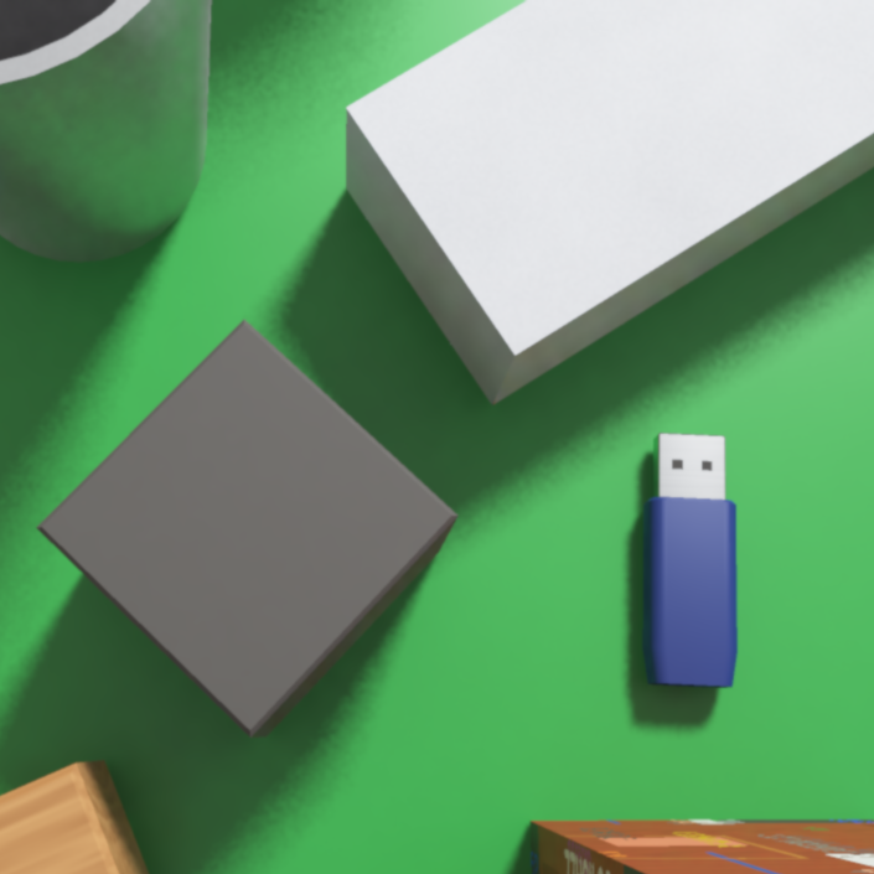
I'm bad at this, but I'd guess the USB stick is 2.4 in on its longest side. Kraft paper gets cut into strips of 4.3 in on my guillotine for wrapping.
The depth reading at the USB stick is 9.6 in.
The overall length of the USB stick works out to 1.8 in.
